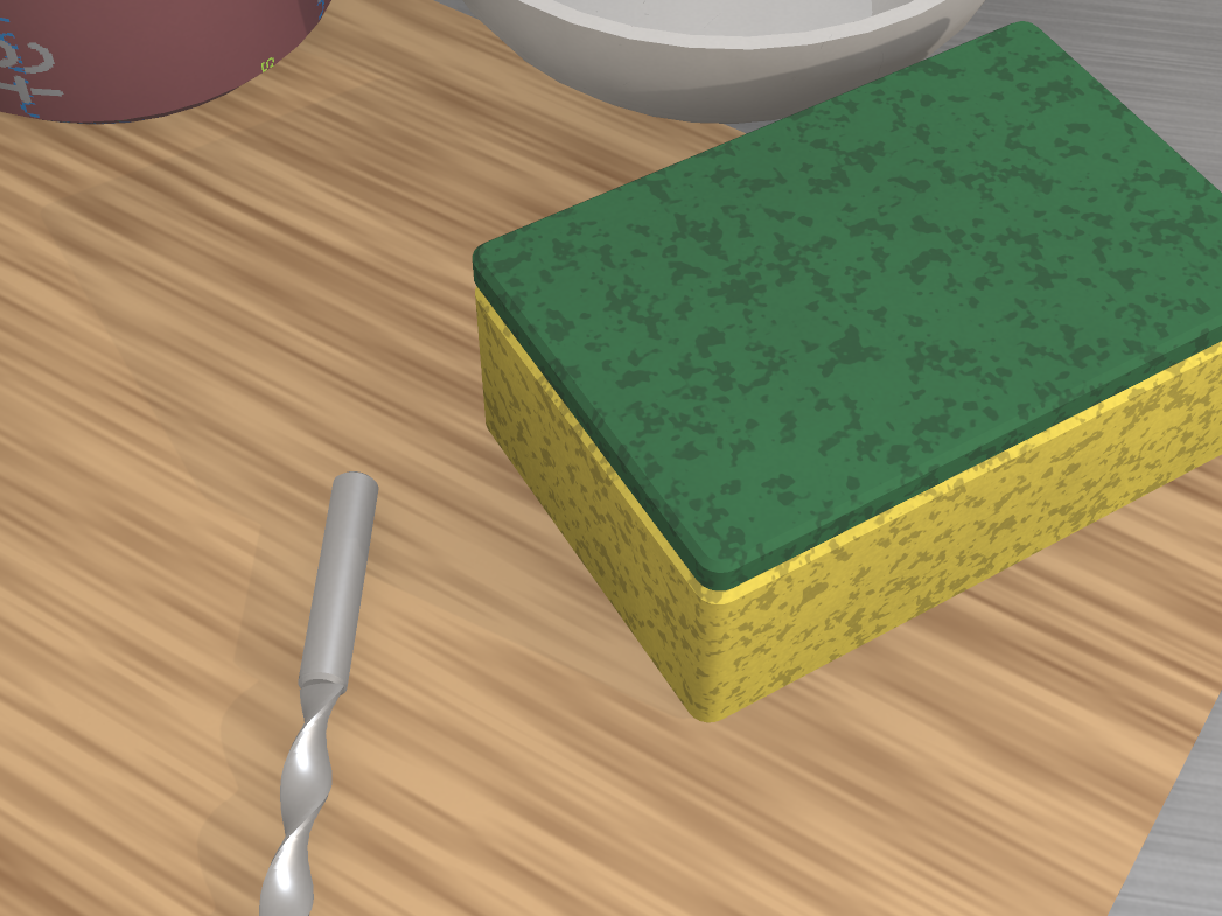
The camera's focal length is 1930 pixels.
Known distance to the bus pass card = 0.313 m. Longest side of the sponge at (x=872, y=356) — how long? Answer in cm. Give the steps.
Distance from the camera ≈ 27.9 cm
Edges: (546, 511), (1193, 168)
Size in pixels = sqrt((1193 - 546)^2 + (511 - 168)^2) = 732 px
Physical size = distance from the camera * size in pixels / focal length = 27.9 * 732 / 1930 = 10.6 cm
